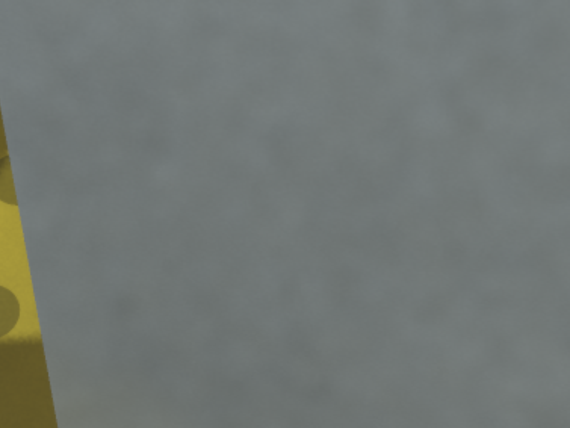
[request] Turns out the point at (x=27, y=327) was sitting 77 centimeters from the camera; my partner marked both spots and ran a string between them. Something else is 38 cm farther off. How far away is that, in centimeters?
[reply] 115 cm
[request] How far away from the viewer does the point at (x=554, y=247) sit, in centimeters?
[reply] 53.6 cm
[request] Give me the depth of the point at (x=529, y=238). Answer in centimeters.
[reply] 53.5 cm
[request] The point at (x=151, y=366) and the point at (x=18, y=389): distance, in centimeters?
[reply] 16.7 cm
